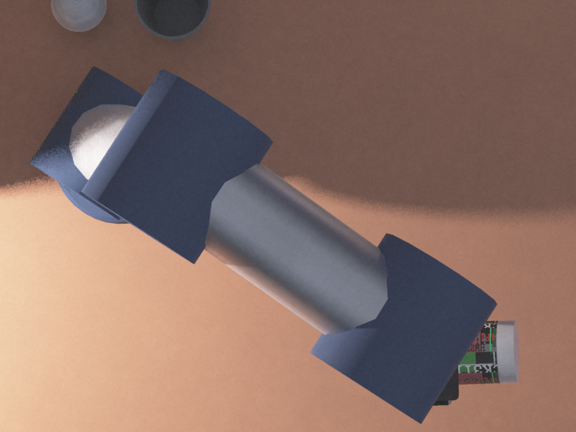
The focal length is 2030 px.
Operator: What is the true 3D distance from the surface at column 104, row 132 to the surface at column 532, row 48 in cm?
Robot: 60 cm
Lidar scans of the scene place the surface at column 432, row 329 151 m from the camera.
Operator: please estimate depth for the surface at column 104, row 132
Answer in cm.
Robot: 168 cm
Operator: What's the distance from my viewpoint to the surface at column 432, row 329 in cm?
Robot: It looks closer to 151 cm, so I'd double-check that 151 m.
